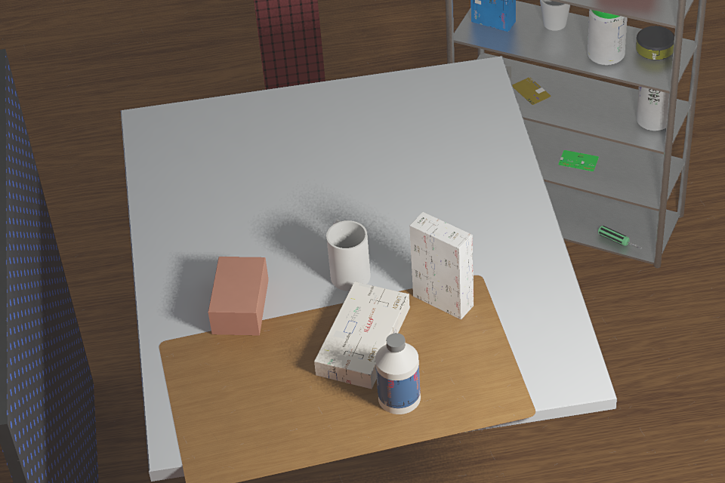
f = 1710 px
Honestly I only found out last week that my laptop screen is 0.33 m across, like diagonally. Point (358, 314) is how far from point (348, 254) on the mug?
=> 0.1 m
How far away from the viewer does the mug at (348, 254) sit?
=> 2.9 m
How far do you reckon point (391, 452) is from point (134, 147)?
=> 0.92 m
